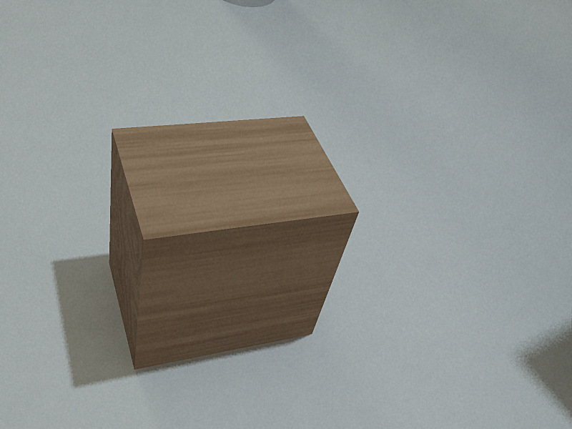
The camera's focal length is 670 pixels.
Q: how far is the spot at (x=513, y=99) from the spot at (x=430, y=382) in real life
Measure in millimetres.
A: 214 millimetres
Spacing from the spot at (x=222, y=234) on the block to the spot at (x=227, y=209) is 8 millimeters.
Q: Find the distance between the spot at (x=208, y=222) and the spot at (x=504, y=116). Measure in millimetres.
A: 232 millimetres
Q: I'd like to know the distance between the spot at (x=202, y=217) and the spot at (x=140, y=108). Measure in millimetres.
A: 140 millimetres
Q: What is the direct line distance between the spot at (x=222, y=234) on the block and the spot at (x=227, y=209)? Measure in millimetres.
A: 8 millimetres
